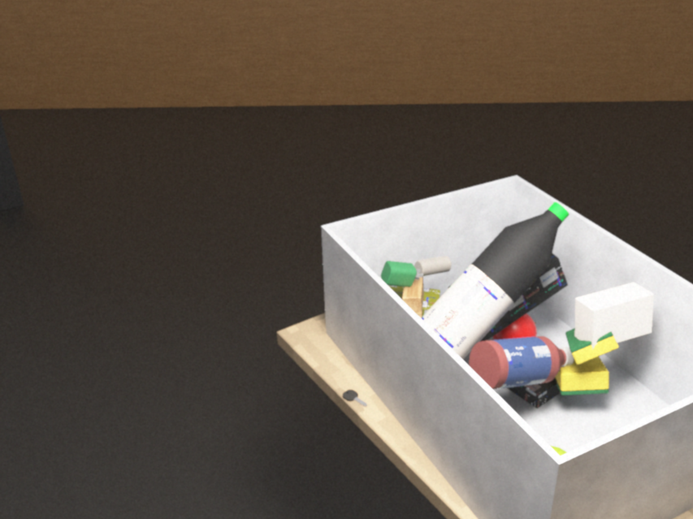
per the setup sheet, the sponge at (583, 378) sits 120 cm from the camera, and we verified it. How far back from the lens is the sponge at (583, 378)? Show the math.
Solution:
Depth ≈ 120.0 cm (as stated)
No estimate is needed, so the answer is 120.0 cm.
